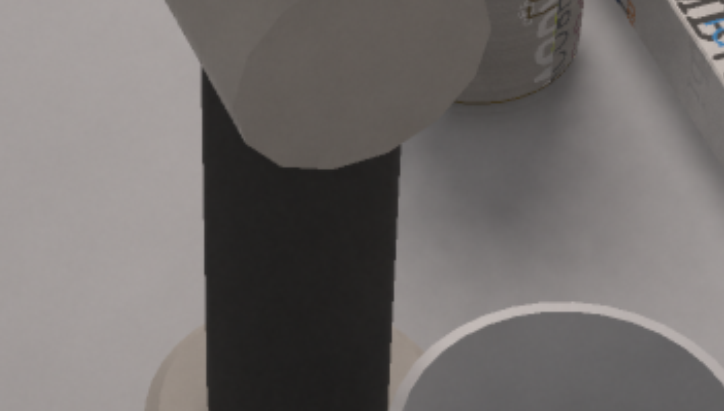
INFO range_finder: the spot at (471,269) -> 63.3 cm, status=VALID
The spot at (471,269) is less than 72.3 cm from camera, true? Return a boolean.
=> true
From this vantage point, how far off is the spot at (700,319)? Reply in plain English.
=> Seen from the camera, the spot at (700,319) lies at a depth of 62.5 cm.
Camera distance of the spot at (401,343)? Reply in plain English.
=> The camera sees the spot at (401,343) at a depth of 58.7 cm.
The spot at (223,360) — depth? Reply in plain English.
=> The spot at (223,360) sits 55 cm from the camera.
